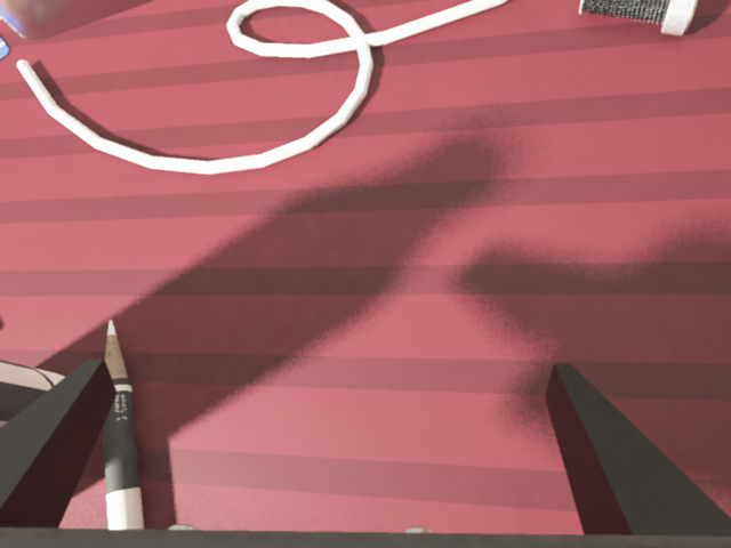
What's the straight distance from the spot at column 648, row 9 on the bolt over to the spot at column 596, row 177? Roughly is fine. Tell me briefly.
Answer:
Around 7 centimetres.
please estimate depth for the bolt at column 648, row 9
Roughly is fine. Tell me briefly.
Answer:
It's about 21 centimetres away.
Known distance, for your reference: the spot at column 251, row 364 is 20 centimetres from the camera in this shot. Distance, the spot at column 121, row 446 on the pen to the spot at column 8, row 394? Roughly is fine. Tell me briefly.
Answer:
It comes to 4 centimetres.
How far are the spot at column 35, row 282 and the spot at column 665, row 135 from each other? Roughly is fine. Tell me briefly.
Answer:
It comes to 26 centimetres.
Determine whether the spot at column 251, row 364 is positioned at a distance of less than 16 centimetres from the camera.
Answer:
No.
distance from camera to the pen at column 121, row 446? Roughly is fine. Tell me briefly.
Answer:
19 centimetres.
